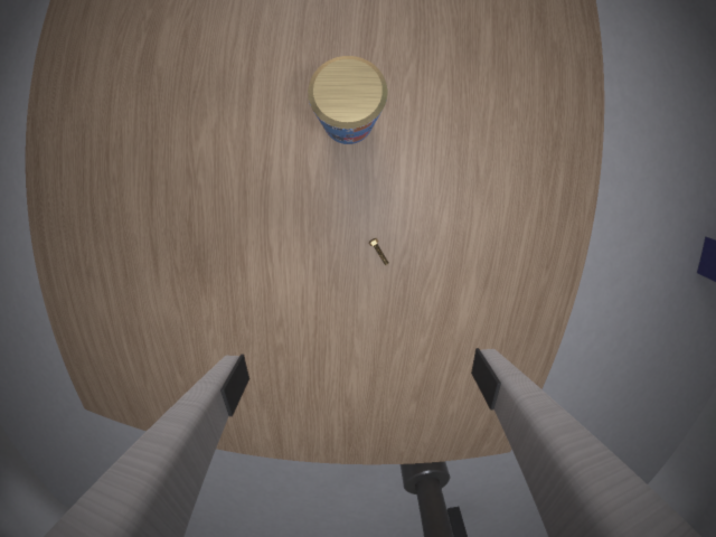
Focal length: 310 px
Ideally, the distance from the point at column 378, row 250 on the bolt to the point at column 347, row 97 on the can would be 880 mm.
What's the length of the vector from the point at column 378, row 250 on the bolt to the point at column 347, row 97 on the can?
190 mm

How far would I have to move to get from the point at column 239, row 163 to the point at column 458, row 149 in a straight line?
244 mm

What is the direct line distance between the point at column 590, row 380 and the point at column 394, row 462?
1574 mm

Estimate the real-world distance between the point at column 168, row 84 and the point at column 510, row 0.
438 mm

